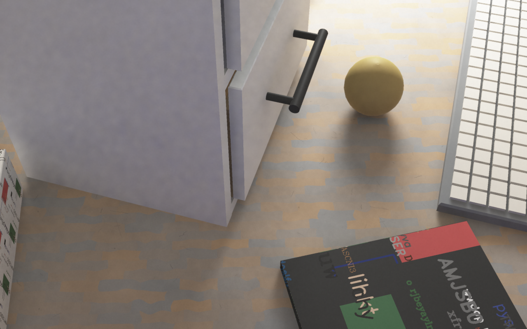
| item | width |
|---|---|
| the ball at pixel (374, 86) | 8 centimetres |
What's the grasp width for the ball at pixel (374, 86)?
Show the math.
Actual size = 8.0 cm (as stated)
So the width is 8.0 cm.
